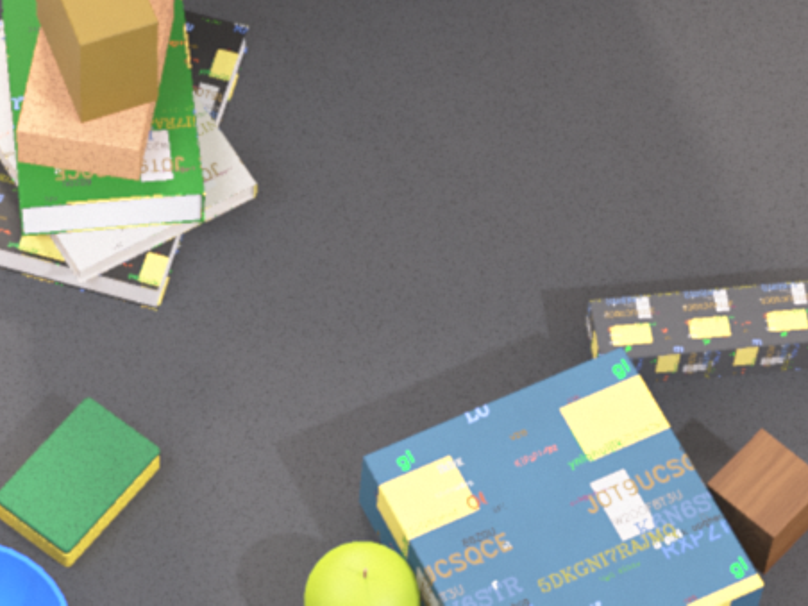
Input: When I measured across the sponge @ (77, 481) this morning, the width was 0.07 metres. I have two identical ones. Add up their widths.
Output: 0.14 metres
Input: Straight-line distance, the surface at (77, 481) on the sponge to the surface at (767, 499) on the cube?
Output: 0.46 metres
